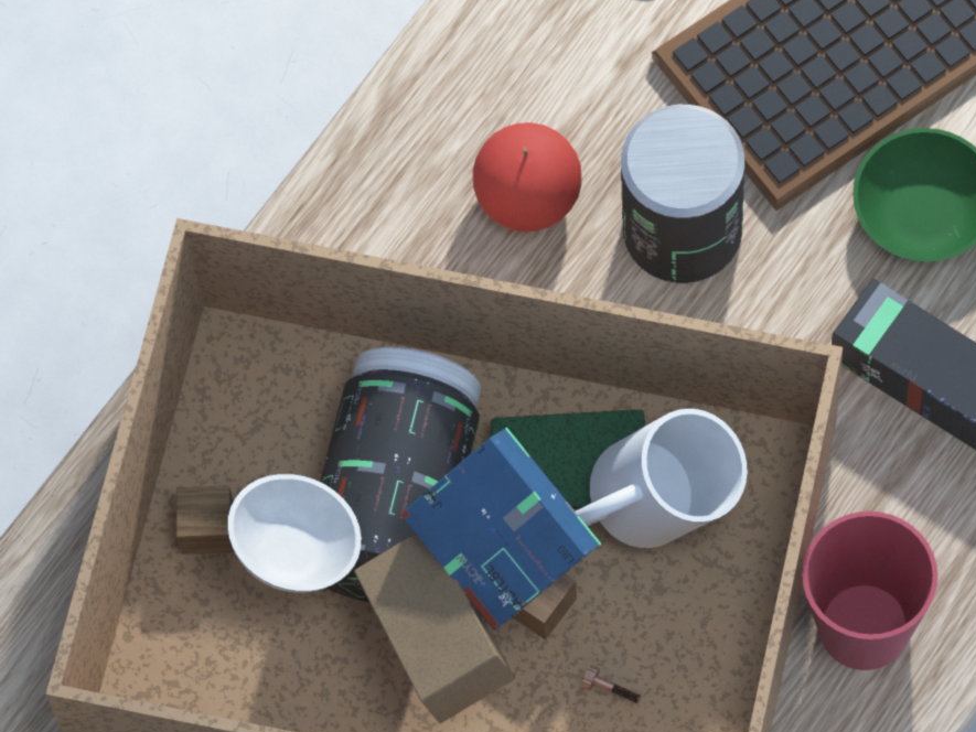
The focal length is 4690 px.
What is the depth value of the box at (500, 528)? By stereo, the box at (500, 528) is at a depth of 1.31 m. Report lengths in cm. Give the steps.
Depth = 131.0 cm, as given
No estimate is needed, so the answer is 131.0 cm.
